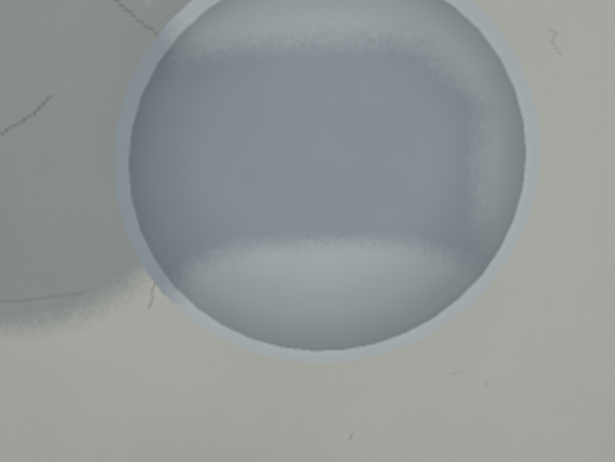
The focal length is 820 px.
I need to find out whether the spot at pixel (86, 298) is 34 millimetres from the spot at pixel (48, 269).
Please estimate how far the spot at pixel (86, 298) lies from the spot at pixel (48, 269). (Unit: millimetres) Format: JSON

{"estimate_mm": 11}

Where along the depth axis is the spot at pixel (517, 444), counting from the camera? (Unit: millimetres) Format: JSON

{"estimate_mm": 220}

